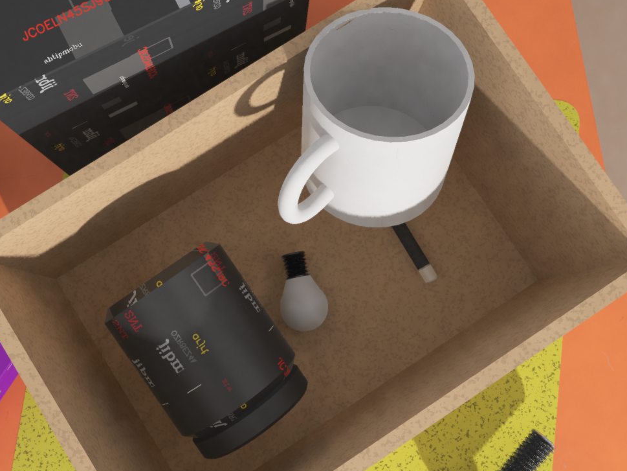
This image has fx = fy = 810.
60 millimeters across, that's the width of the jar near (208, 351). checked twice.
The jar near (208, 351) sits 338 millimeters from the camera.
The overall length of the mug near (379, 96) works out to 92 millimeters.
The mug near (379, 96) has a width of 61 millimeters.
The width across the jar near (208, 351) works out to 60 millimeters.
